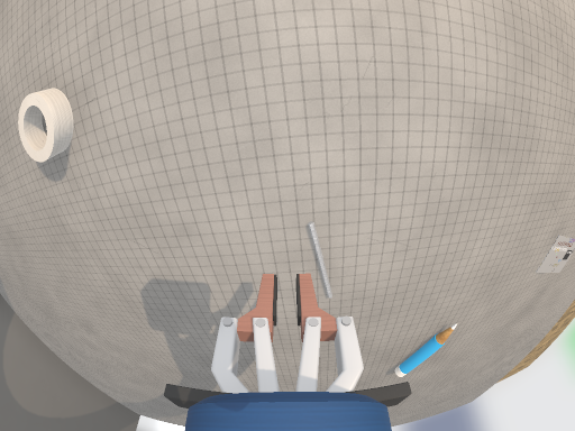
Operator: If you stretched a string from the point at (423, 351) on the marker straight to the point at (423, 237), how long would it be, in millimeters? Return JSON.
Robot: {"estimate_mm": 171}
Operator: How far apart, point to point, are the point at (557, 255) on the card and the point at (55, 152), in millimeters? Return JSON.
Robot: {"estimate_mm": 493}
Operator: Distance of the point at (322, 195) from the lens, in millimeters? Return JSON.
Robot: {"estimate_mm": 143}
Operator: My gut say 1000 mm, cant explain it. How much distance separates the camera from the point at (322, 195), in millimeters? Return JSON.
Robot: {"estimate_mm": 143}
